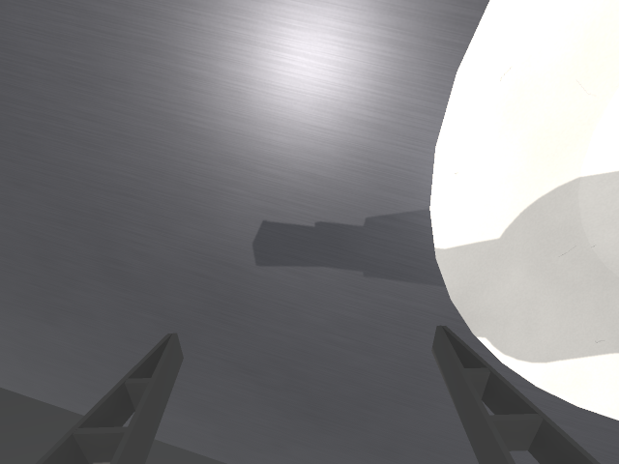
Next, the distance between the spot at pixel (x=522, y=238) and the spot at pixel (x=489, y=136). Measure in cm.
4.3
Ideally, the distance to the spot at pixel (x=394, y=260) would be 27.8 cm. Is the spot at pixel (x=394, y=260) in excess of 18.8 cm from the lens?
no
